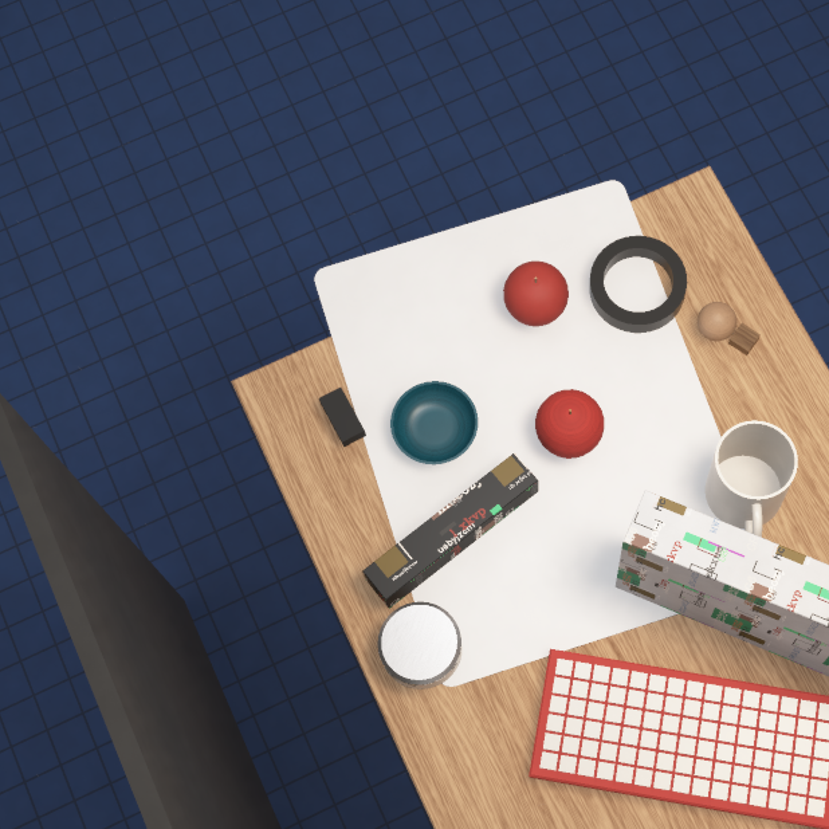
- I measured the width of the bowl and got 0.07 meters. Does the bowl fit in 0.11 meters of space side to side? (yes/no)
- Yes
